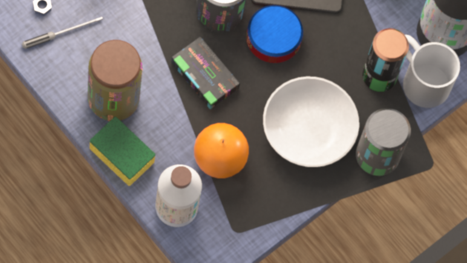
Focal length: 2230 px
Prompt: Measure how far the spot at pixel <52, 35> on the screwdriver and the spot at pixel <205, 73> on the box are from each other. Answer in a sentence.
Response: The 3D distance between the spot at pixel <52, 35> on the screwdriver and the spot at pixel <205, 73> on the box comes to 0.24 metres.

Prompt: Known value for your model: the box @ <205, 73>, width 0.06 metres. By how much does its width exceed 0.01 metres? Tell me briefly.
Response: It works out to 0.05 metres.

